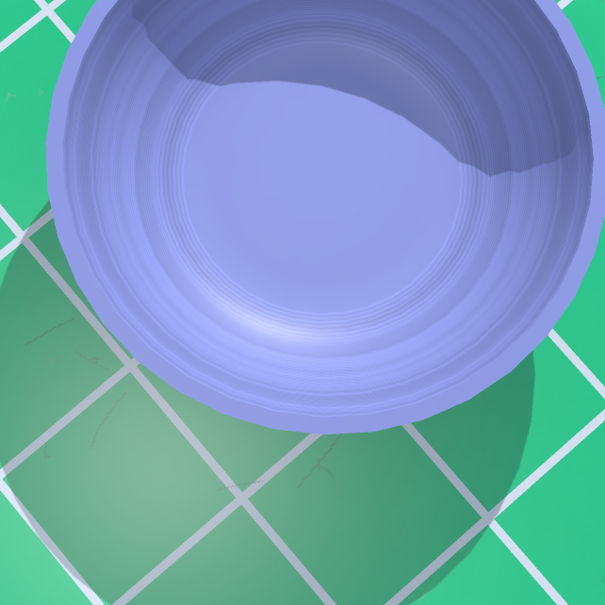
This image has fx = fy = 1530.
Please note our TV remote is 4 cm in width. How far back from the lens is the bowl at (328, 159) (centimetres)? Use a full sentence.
The camera is separated from the bowl at (328, 159) by 29.1 cm.

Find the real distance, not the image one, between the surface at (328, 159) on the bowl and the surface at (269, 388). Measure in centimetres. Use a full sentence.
The straight-line distance between the surface at (328, 159) on the bowl and the surface at (269, 388) is 4.8 cm.

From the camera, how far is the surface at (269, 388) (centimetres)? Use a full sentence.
The surface at (269, 388) is at a depth of 27.1 cm.

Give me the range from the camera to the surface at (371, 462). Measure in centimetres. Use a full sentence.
The z-distance from the camera to the surface at (371, 462) is 28.7 cm.

